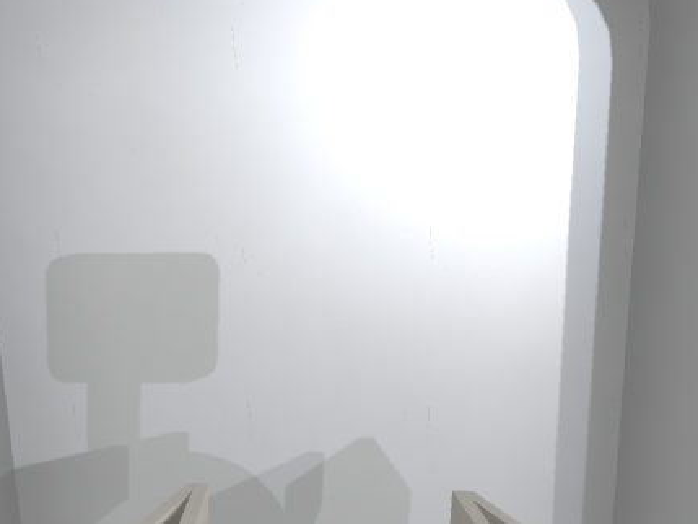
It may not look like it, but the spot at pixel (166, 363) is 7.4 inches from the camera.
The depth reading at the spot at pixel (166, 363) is 7.4 inches.
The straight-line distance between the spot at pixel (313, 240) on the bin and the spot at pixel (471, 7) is 3.1 inches.
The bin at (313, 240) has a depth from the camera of 7.3 inches.
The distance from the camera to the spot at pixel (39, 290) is 7.2 inches.
